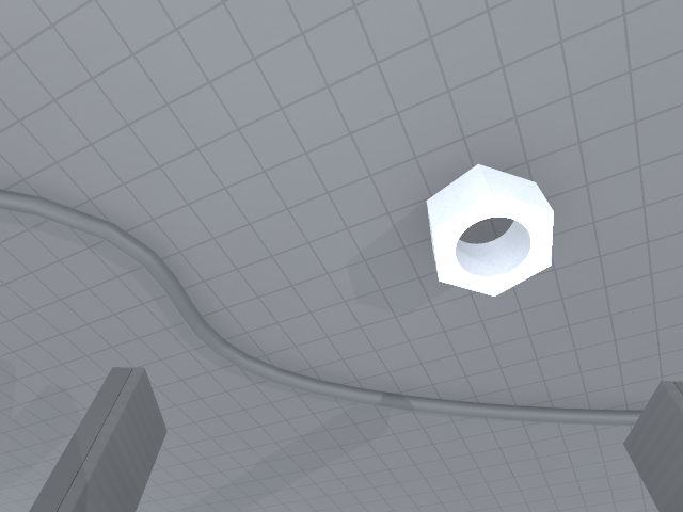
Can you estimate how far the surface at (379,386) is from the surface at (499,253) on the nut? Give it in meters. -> Roughly 0.068 m.
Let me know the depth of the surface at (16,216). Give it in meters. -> Roughly 0.121 m.
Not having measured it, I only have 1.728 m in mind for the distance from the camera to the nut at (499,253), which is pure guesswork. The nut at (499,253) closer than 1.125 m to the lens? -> Yes.
